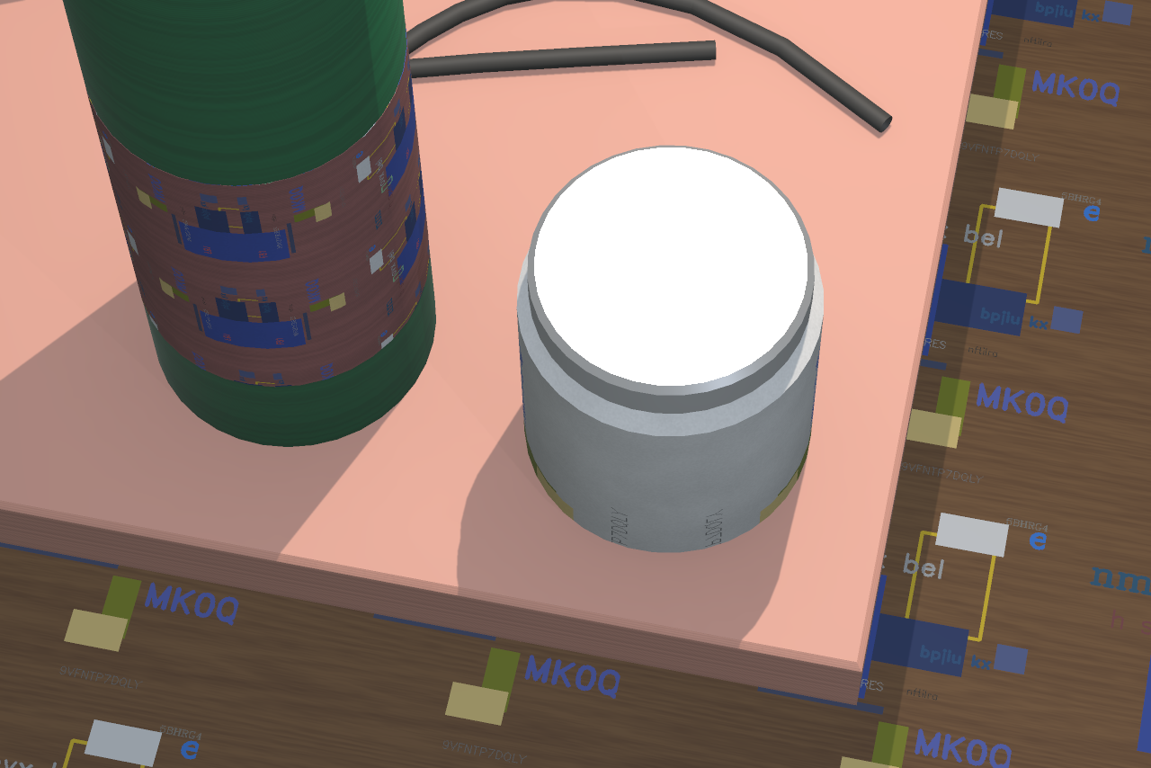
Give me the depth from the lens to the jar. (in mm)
Approx. 926 millimetres
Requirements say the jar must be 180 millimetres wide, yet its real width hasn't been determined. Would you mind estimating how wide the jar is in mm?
Approx. 84 millimetres
